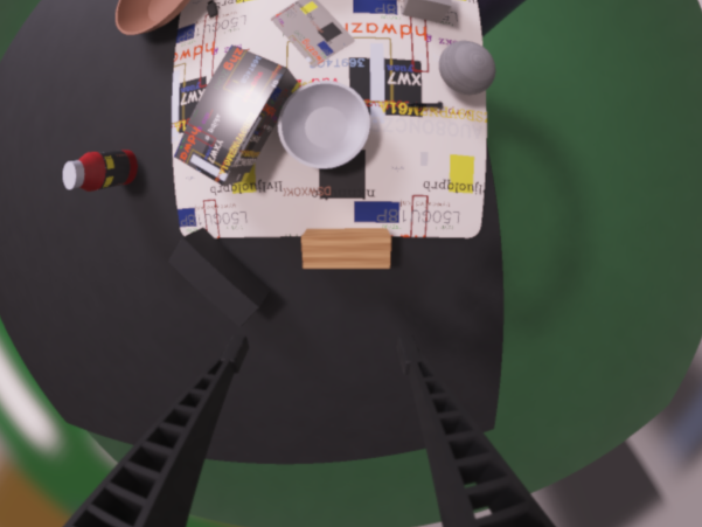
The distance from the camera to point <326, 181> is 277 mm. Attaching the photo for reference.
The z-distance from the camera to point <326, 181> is 277 mm.
